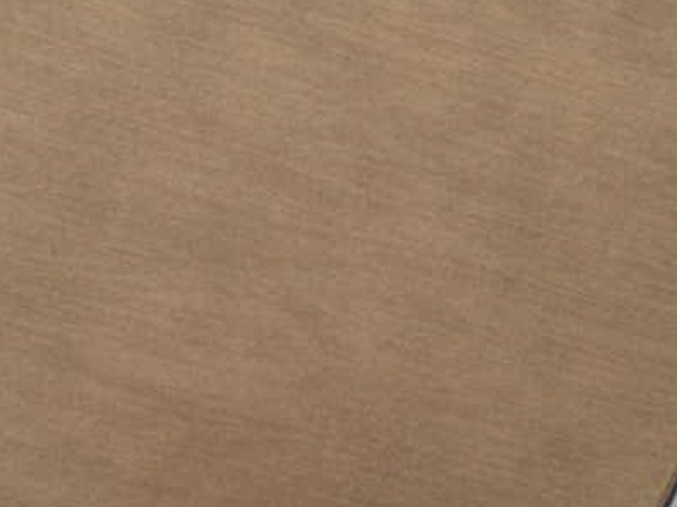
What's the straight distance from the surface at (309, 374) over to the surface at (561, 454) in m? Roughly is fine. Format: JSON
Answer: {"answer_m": 0.14}
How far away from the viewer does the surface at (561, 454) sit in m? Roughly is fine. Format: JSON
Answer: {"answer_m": 0.92}
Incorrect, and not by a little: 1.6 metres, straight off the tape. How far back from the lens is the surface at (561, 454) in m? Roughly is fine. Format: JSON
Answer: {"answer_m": 1.6}
